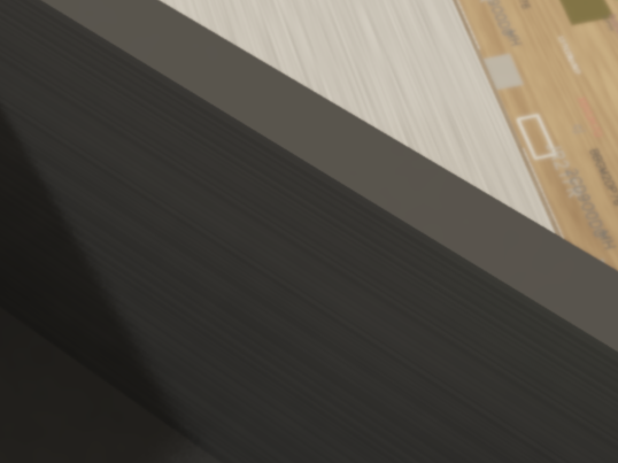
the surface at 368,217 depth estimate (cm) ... 28.4
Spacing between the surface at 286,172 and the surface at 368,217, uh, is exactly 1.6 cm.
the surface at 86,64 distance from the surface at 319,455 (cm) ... 9
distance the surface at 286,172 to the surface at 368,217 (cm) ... 1.6
